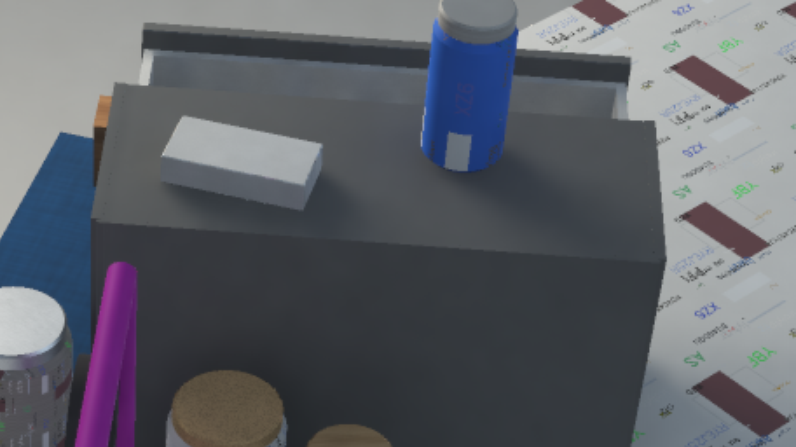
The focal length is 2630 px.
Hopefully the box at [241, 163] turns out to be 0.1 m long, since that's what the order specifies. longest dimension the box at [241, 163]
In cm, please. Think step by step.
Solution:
Distance from the camera ≈ 191.4 cm
Opposite edges: (166, 147), (317, 178)
Apparent size = sqrt((317 - 166)^2 + (178 - 147)^2) = 154 px
Real size = distance from the camera * apparent size / focal length = 191.4 * 154 / 2630 = 11.2 cm
